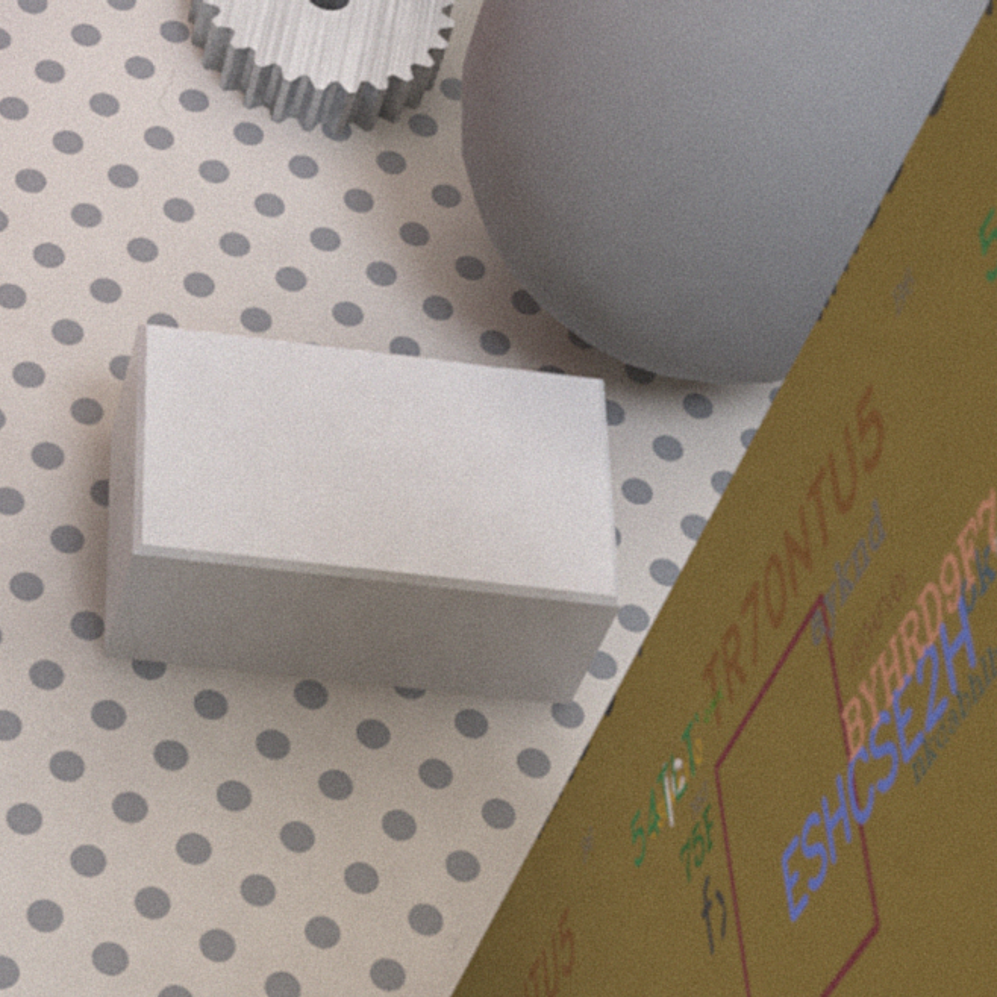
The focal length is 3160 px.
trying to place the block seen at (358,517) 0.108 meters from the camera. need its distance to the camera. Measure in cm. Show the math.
Physical span ≈ 3.8 cm
Edges: (349, 681), (382, 354)
Span in the image = sqrt((382 - 349)^2 + (681 - 354)^2) = 329 px
Depth = focal length * physical span / span in the image = 3160 * 3.8 / 329 = 36.5 cm
